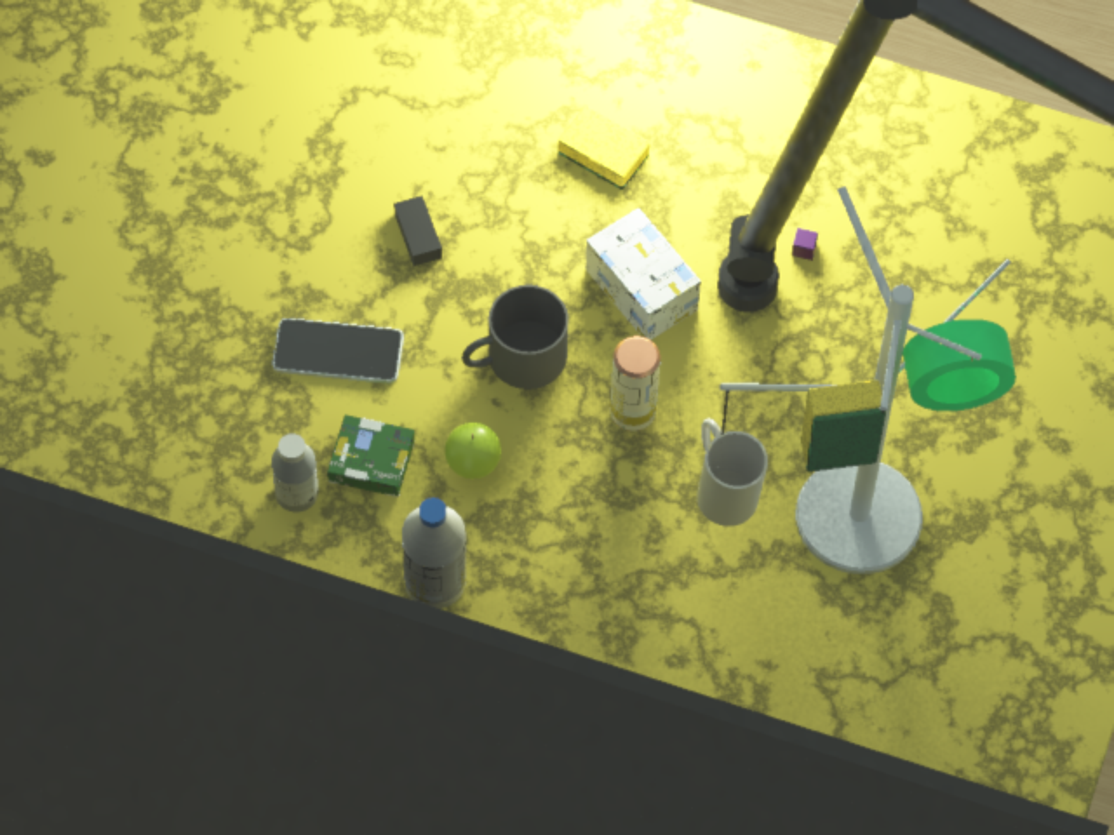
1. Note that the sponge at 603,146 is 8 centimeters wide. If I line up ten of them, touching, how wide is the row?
80 centimeters.
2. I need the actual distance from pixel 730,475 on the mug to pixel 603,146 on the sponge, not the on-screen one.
~65 centimeters.
